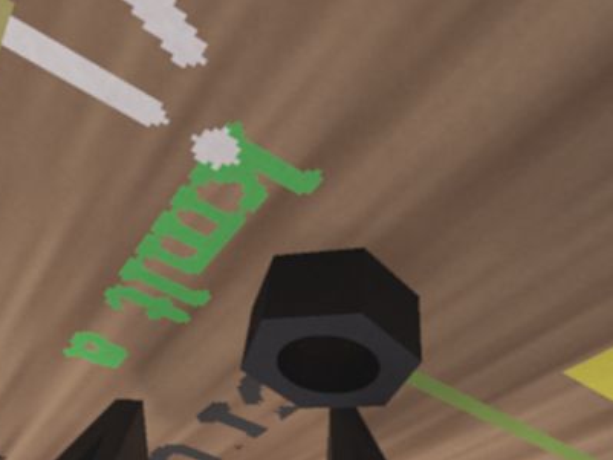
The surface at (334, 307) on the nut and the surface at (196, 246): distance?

Approximately 20 mm.

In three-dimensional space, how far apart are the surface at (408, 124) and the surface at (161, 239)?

Estimated: 33 mm.

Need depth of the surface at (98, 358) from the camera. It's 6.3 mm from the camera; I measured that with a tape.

It looks closer to 96 mm, so I'd double-check that 6.3 mm.

